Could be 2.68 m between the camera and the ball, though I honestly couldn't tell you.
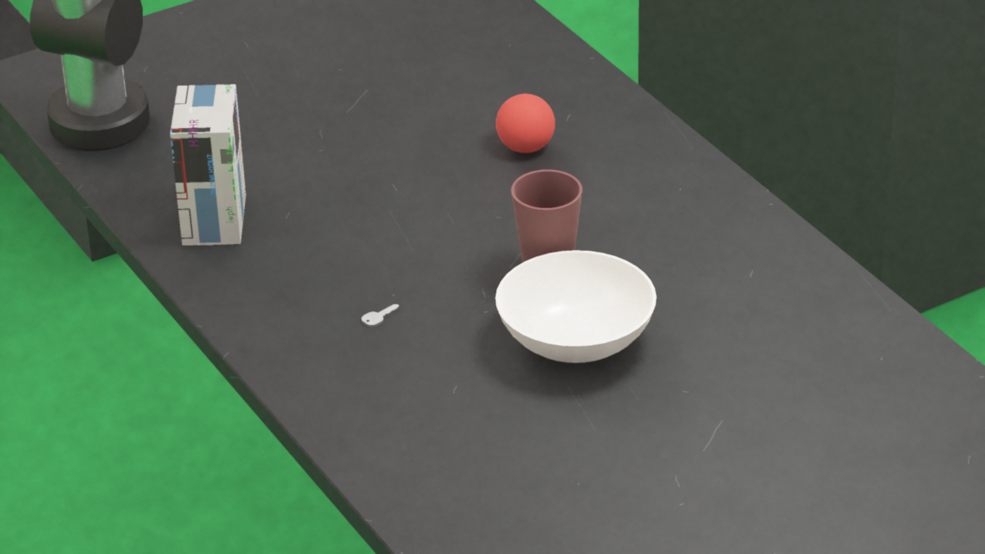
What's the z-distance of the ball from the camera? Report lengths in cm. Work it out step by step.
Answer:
True span ≈ 6.9 cm
Opposite edges: (496, 123), (554, 123)
Span in pixels = 554 − 496 = 58 px
Focal length ≈ 2800 px
Distance from the camera = focal length × true span ÷ span in pixels = 2800 × 6.9 ÷ 58 = 333.1 cm
